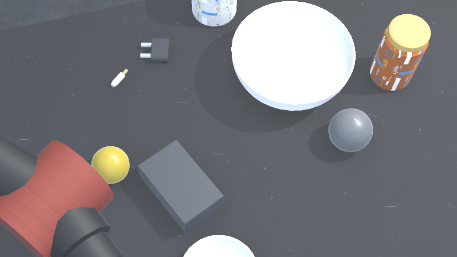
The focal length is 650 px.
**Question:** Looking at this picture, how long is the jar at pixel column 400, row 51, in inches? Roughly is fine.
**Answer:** 5 inches.

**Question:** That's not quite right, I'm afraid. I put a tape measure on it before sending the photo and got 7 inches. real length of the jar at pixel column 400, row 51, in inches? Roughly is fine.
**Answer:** 7 inches, as you mentioned.

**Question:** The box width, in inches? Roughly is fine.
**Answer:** 4 inches

